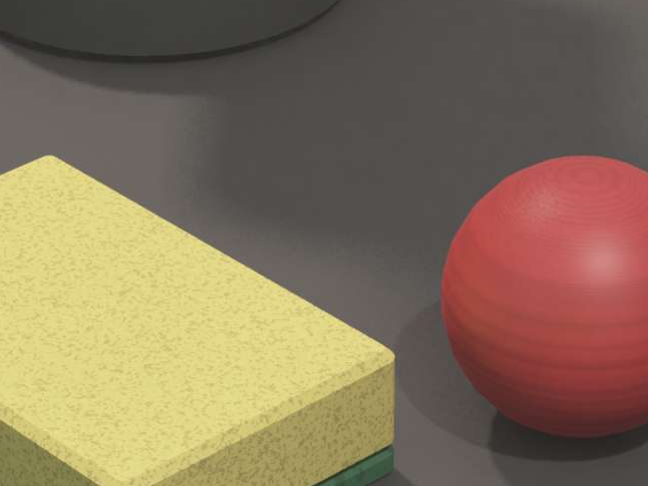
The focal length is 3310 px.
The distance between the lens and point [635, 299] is 659 mm.
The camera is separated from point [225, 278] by 692 mm.
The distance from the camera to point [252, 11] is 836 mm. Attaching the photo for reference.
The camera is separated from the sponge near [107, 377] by 660 mm.
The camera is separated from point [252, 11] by 836 mm.
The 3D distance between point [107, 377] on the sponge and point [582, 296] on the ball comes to 96 mm.
